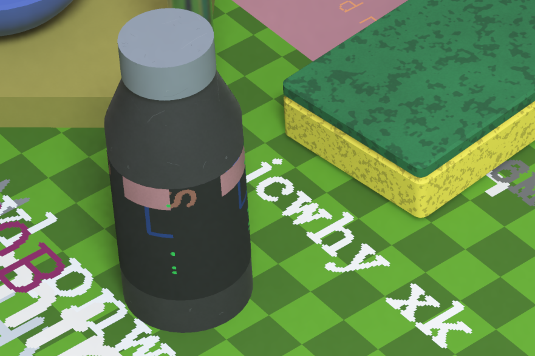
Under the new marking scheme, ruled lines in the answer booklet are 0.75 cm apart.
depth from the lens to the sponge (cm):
86
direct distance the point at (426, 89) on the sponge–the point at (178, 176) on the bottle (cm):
13
